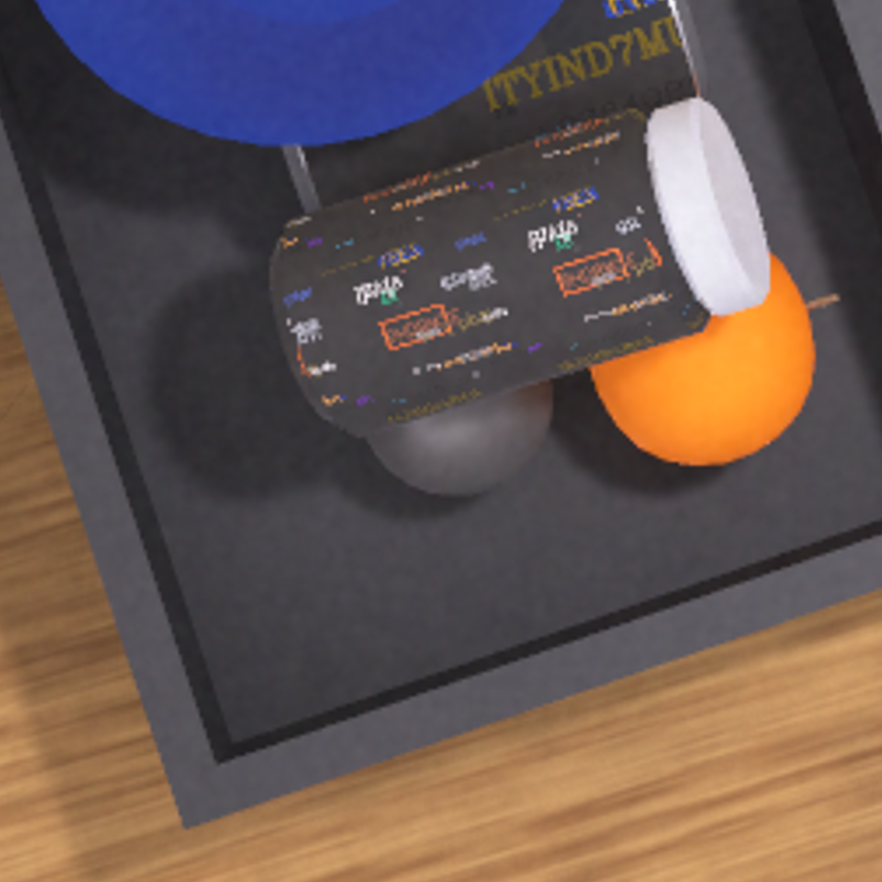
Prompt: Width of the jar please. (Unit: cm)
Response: 6.1 cm

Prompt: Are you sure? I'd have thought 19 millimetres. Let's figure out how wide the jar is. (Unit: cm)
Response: 6.1 cm

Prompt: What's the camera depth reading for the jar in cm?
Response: 94.2 cm

